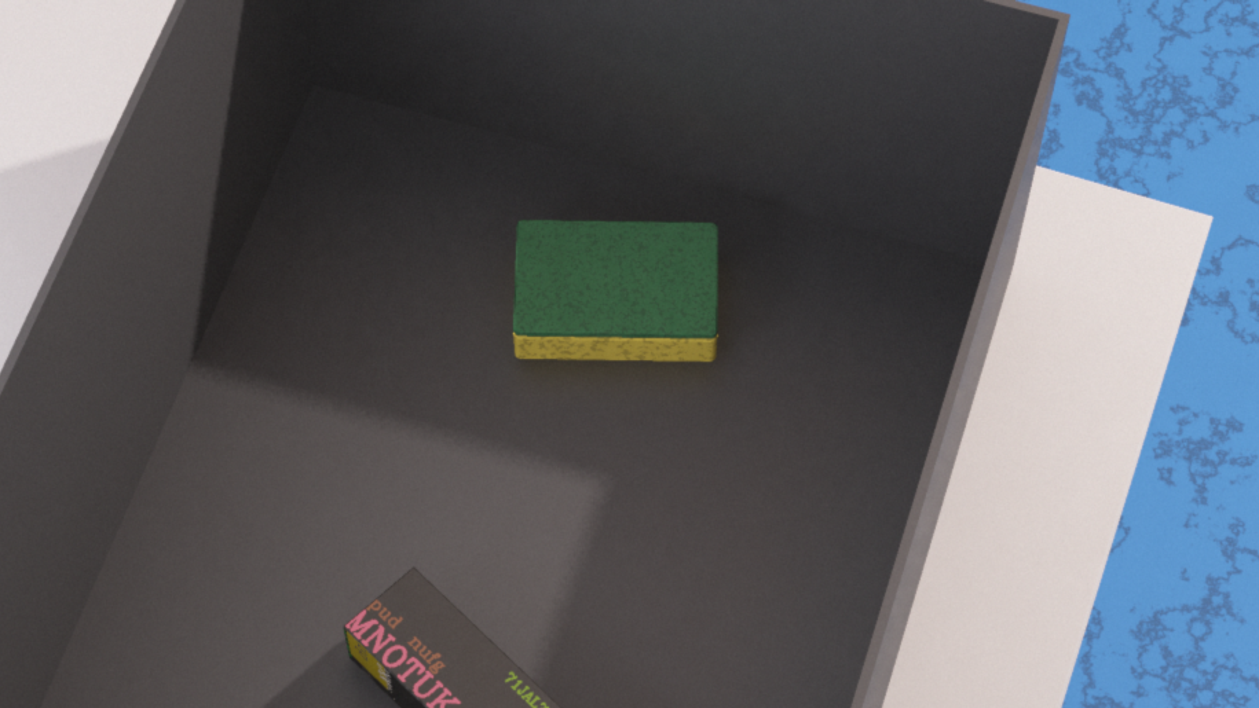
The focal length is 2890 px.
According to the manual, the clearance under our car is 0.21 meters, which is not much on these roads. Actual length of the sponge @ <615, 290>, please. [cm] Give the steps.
Distance: about 149.6 cm
Edge pixels: (515, 289), (717, 292)
Size in the image = sqrt((717 - 515)^2 + (292 - 289)^2) = 202 px
Actual size = distance * size in the image / focal length = 149.6 * 202 / 2890 = 10.5 cm
